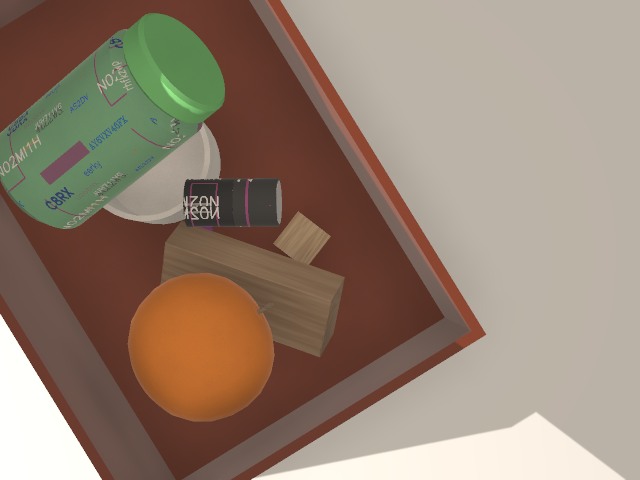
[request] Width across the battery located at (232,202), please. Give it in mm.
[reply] 25
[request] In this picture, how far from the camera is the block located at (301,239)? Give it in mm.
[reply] 918
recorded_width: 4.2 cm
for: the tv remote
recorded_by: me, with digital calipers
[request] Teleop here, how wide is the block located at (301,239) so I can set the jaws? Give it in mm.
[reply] 23
